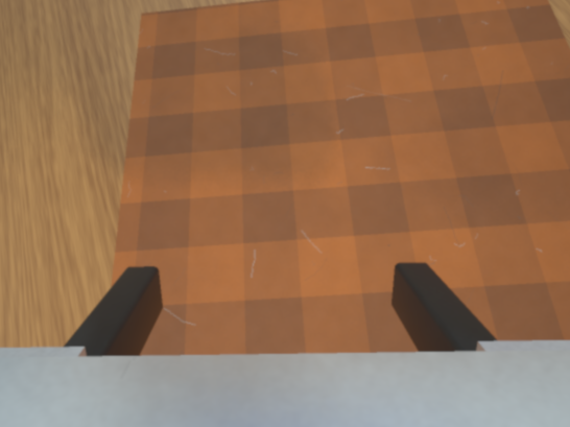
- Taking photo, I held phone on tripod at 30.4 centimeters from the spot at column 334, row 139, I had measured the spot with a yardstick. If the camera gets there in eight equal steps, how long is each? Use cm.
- That would be 3.8 centimeters.
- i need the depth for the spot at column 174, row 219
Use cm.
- That's 28.6 centimeters.
